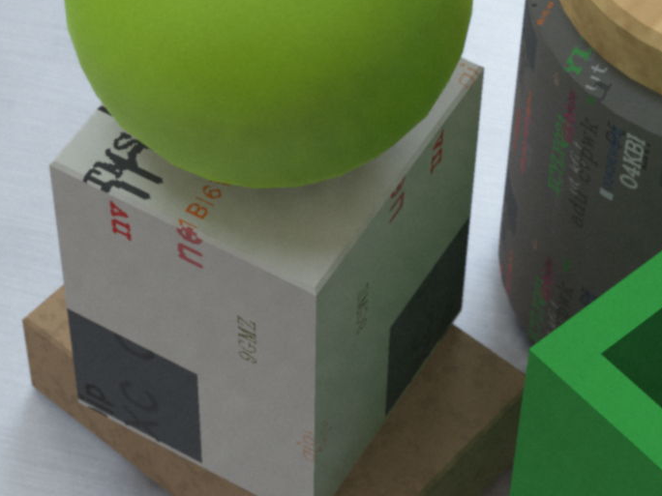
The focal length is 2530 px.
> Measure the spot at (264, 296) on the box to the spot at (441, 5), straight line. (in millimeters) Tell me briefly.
Around 64 millimeters, point to point.
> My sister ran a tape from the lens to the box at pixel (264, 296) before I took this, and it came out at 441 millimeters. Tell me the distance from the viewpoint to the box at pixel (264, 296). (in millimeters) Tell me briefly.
441 millimeters.
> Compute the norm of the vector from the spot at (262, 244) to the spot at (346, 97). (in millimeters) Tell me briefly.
Straight line: 42 millimeters.
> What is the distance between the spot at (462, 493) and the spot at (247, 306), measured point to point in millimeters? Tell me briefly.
92 millimeters
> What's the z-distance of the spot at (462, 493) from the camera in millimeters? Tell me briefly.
The depth is 519 millimeters.
